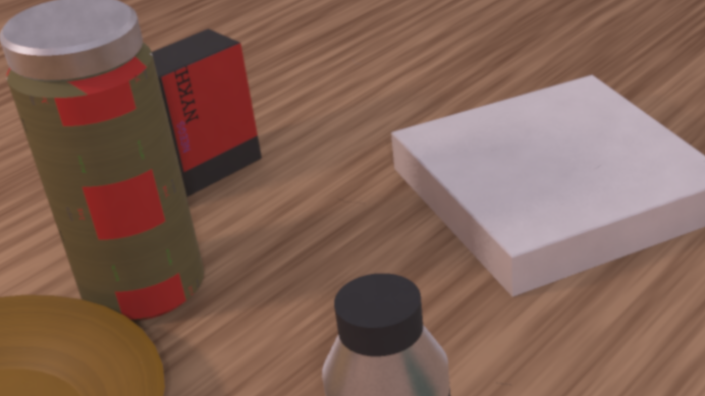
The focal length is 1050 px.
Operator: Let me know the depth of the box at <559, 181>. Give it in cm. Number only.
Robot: 56.3
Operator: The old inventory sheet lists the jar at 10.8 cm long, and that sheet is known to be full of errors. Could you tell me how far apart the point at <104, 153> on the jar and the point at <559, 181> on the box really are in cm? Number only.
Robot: 23.1
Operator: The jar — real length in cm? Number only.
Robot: 15.1
